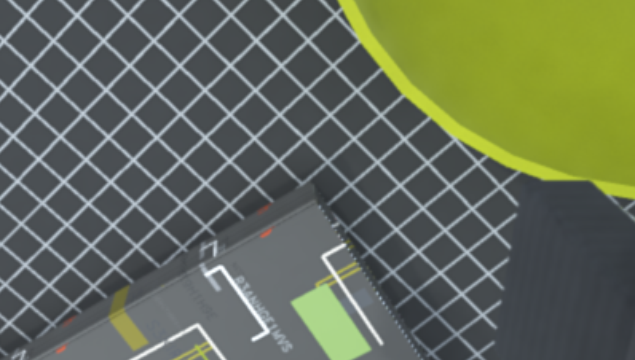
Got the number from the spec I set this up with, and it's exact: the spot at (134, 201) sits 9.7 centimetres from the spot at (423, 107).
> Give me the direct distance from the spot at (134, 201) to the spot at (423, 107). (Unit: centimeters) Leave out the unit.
9.7
